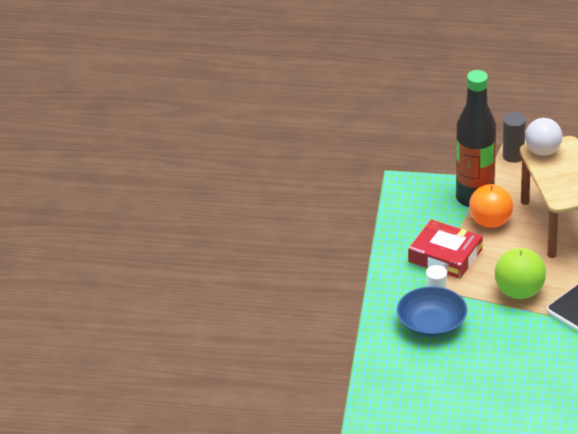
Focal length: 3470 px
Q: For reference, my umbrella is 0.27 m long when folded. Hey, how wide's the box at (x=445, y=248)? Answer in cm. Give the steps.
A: Depth ~ 518.7 cm
Edge pixels: (415, 239), (475, 258)
Size in the image = sqrt((475 - 415)**2 + (258 - 239)**2) = 63 px
Real size = depth * size in the image / focal length = 518.7 * 63 / 3470 = 9.4 cm
